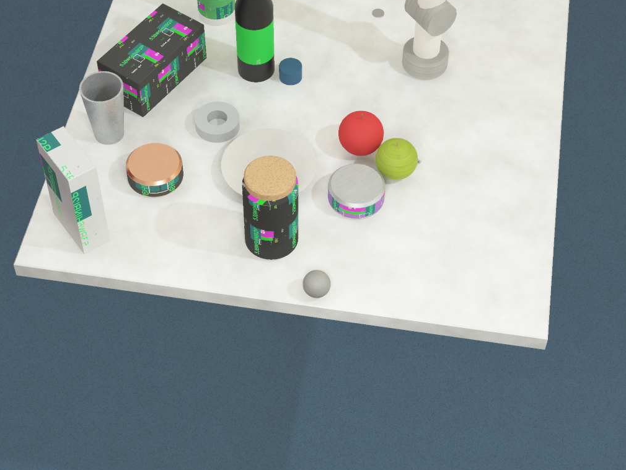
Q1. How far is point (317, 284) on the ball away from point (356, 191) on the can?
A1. 0.18 m

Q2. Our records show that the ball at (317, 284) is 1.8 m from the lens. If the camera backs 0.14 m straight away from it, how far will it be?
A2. 1.94 m

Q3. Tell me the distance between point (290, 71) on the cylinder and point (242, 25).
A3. 0.12 m

